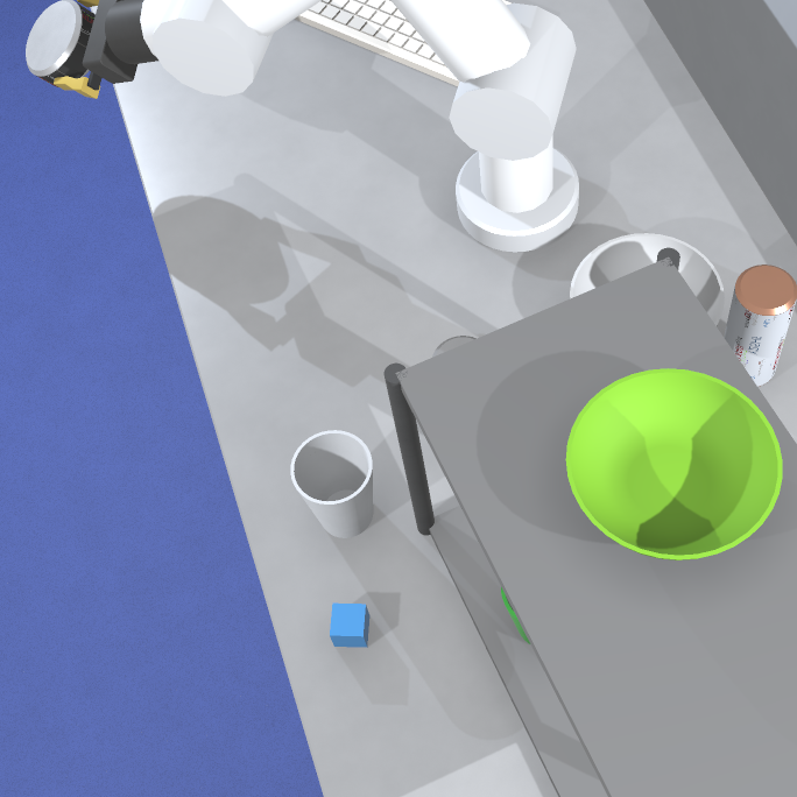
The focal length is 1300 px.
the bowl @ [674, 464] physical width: 139 millimeters
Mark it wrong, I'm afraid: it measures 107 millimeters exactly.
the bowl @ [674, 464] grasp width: 107 millimeters
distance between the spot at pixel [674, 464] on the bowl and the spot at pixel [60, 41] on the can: 605 millimeters
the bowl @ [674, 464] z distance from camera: 681 millimeters
